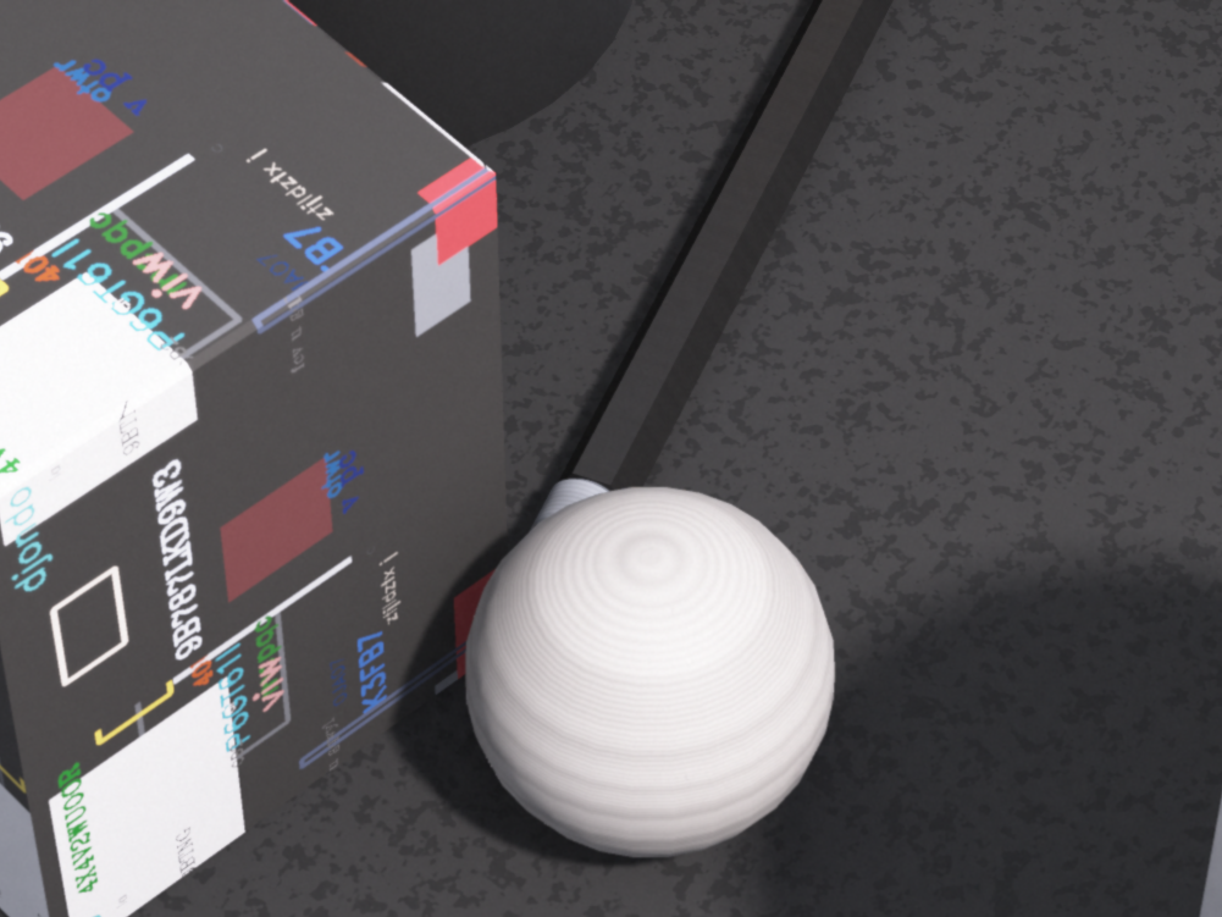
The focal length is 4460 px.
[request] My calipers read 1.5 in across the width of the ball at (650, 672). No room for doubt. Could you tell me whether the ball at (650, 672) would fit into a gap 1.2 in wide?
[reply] no
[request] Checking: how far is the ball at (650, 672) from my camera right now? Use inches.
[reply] 17.7 in
